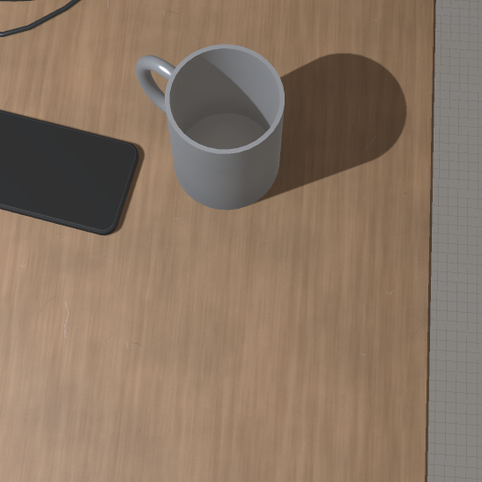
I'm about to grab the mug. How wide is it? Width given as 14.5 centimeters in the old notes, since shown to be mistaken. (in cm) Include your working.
Depth ≈ 75.0 cm
Edge pixels: (170, 140), (283, 95)
Size in pixels = √((283 − 170)² + (140 − 95)²) = 122 px
Focal length ≈ 1180 px
Real size = depth × size in pixels / focal length = 75.0 × 122 / 1180 = 7.8 cm
